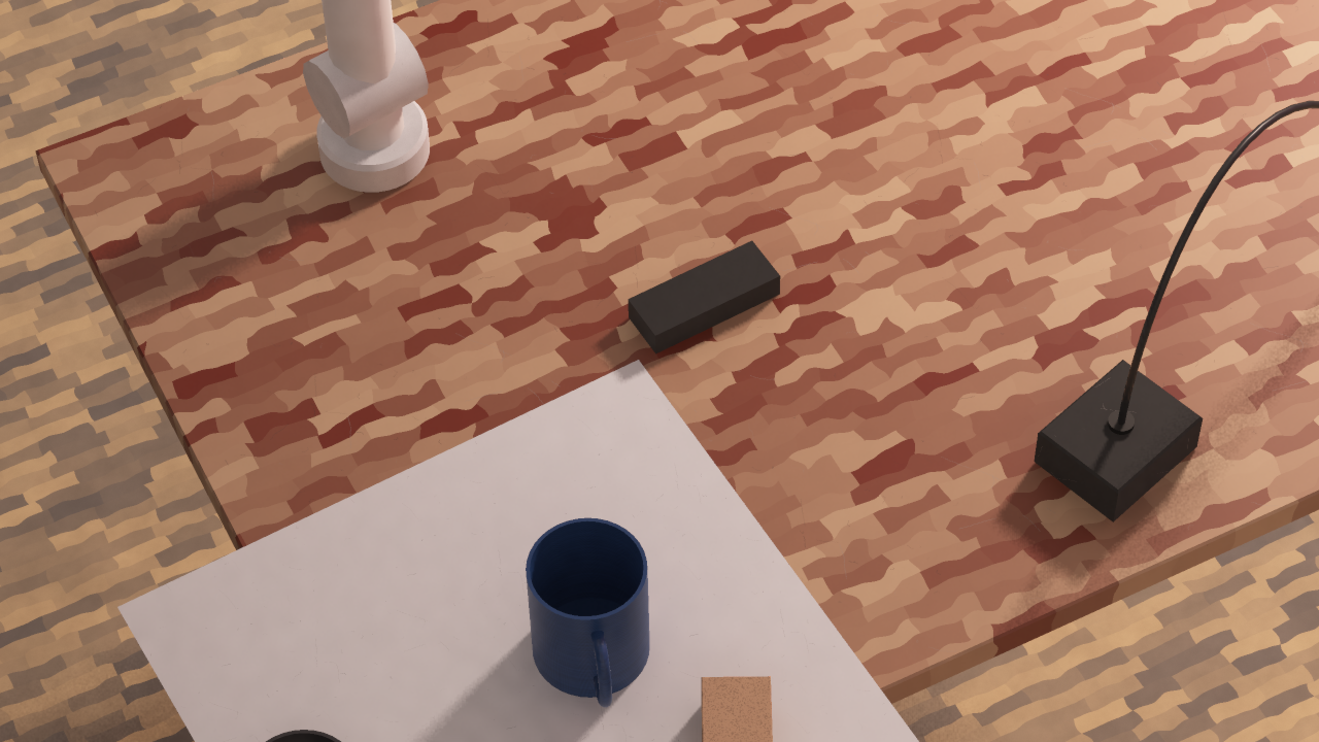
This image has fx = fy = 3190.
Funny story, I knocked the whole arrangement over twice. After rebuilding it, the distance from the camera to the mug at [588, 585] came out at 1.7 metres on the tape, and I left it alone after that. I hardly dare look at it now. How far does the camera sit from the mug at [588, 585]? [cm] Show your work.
Depth = 170.0 cm, as given
Answer: 170.0 cm
